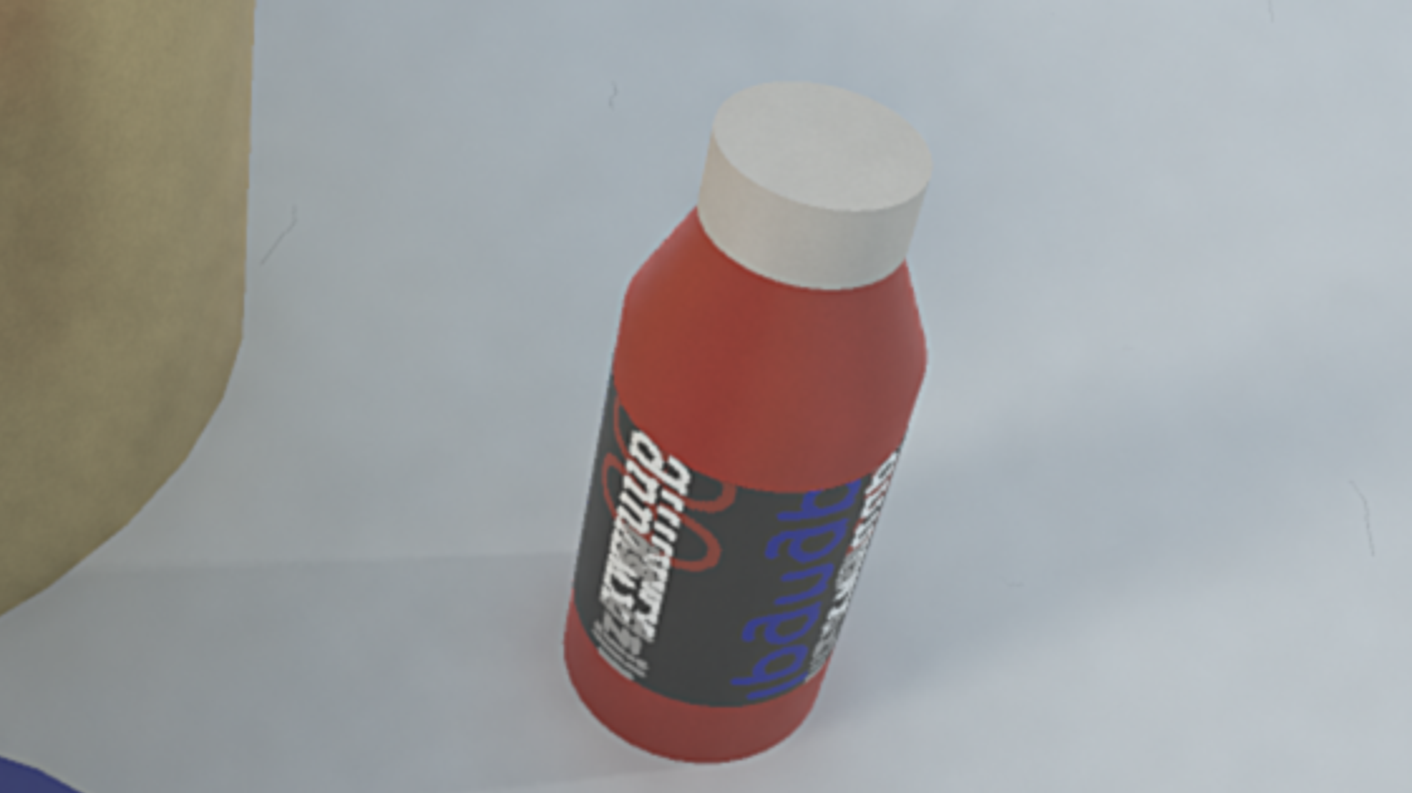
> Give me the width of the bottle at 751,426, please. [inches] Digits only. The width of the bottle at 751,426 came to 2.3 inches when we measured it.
2.3
